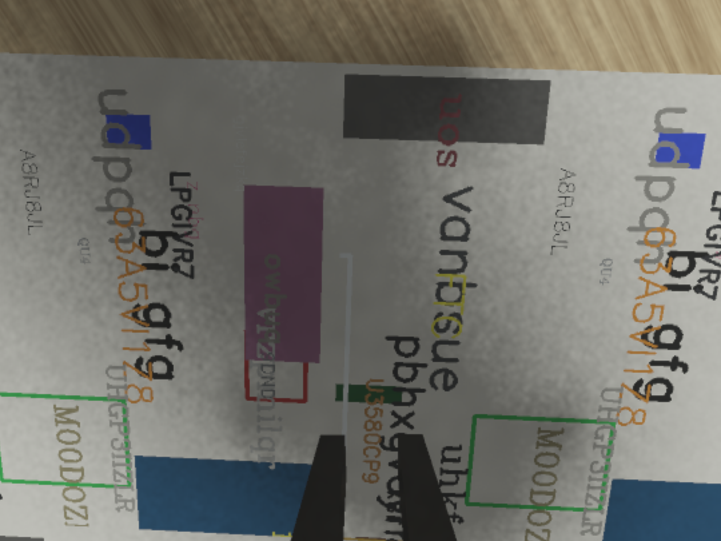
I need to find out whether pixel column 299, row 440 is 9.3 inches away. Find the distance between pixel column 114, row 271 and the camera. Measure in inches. 7.1
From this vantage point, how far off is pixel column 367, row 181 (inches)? 6.8
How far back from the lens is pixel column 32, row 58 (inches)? 6.5
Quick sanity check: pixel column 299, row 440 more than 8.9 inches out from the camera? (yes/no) No.
